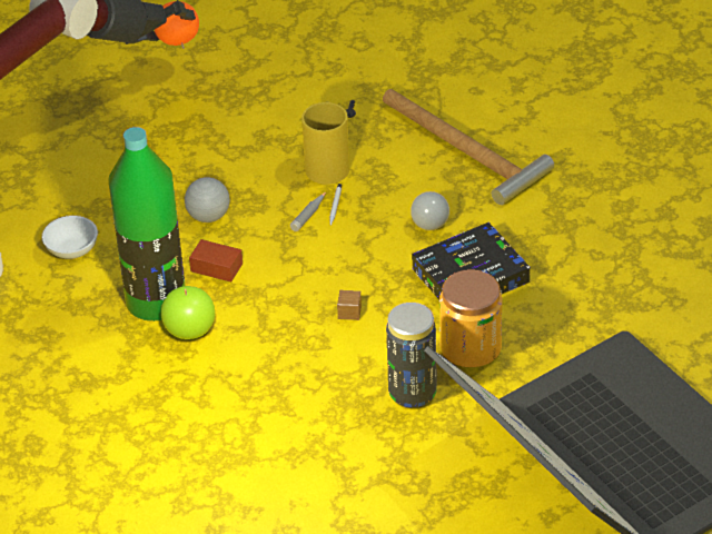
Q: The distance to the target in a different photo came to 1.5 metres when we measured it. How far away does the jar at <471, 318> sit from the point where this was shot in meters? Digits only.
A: 3.13
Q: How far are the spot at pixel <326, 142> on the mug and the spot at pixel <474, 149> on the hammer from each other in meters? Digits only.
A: 0.23
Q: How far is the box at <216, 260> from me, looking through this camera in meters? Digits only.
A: 3.33
